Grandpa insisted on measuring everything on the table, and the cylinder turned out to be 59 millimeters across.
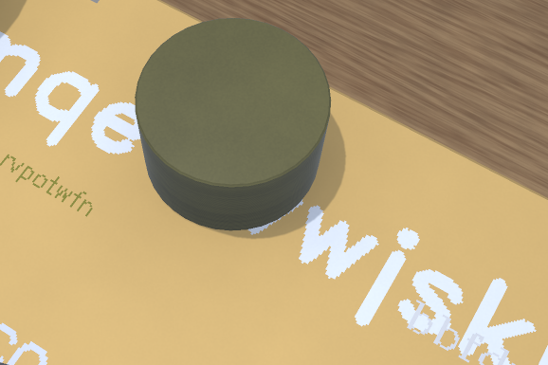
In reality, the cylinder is 59 millimeters wide.
